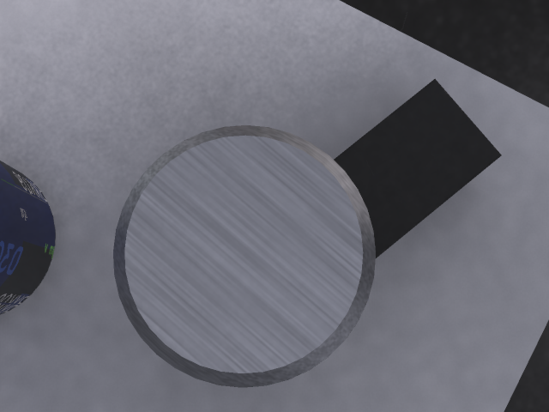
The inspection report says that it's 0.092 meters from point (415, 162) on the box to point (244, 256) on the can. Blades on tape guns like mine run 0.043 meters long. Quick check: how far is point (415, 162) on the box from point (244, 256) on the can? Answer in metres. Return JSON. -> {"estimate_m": 0.092}
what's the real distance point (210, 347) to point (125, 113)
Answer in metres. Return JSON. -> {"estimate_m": 0.139}
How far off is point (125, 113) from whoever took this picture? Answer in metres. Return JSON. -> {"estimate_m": 0.303}
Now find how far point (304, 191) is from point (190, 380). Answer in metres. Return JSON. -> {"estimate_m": 0.12}
